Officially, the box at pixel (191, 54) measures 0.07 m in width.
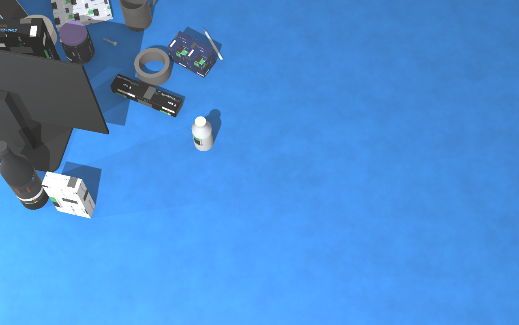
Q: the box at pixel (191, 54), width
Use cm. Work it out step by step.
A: True span ≈ 7.0 cm (from the question)
So the width is 7.0 cm.
